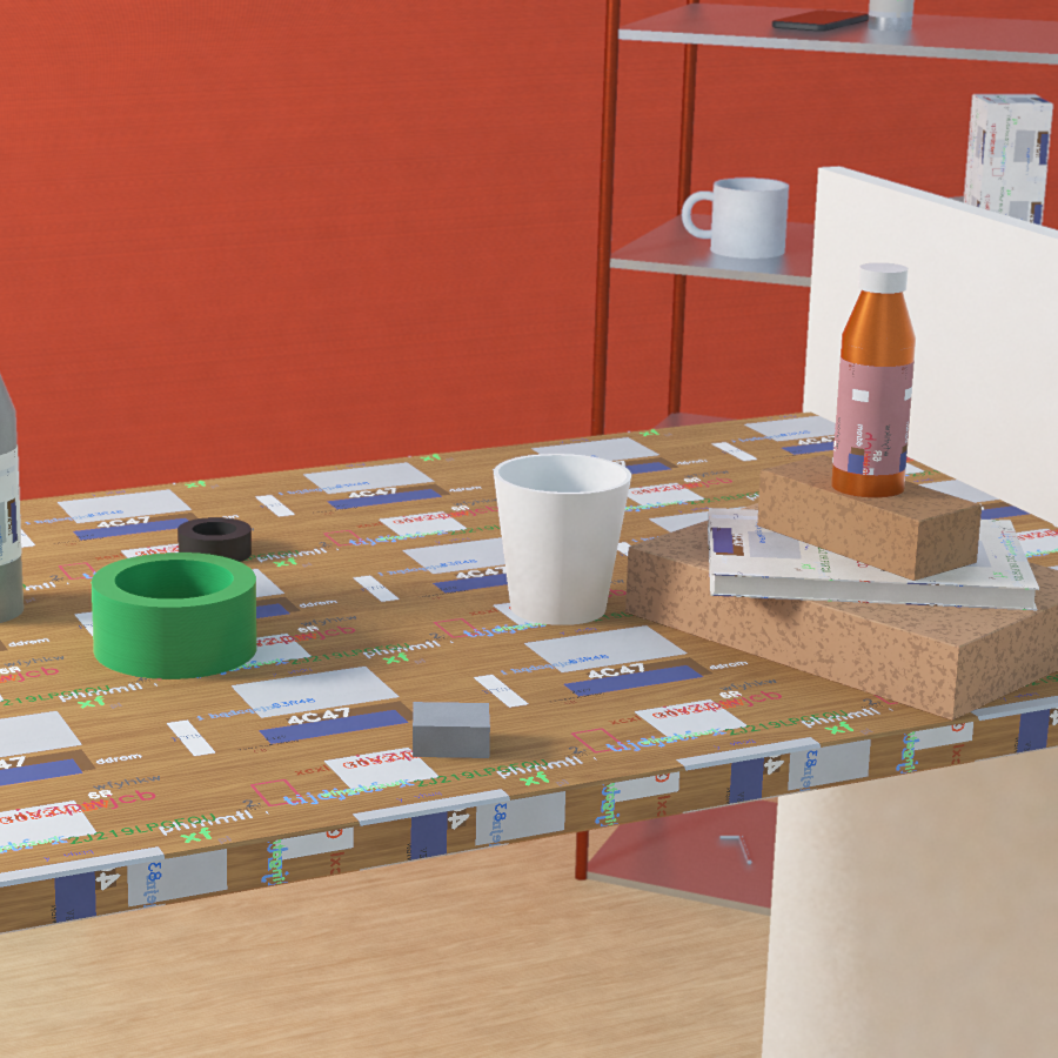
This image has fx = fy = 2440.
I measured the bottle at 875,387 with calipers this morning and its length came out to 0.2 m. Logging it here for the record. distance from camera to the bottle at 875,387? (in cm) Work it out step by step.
Real span ≈ 20.0 cm (from the question)
Opposite edges: (867, 497), (883, 262)
Span in pixels = √((883 - 867)² + (497 - 262)²) = 236 px
Distance from the camera = focal length × real span / span in pixels = 2440 × 20.0 / 236 = 206.8 cm
